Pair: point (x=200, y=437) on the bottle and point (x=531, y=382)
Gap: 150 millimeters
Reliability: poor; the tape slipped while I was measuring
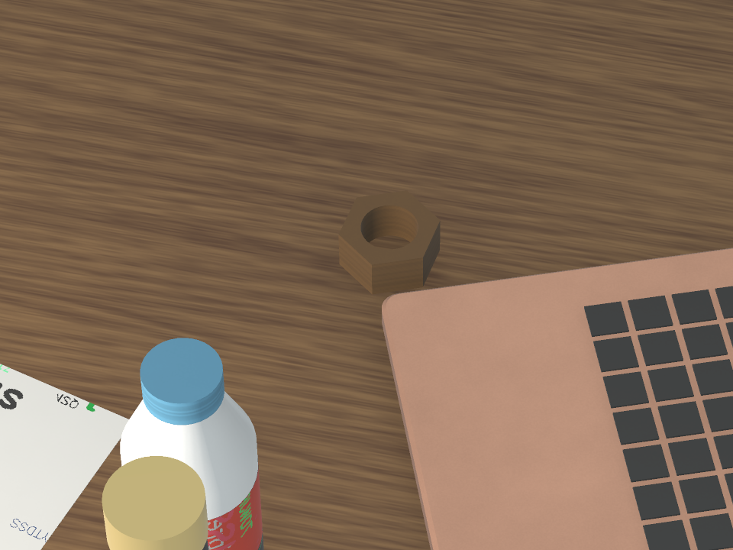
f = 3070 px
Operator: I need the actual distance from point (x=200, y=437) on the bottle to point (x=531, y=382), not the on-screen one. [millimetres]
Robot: 204 millimeters
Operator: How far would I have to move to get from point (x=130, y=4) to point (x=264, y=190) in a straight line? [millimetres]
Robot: 133 millimeters
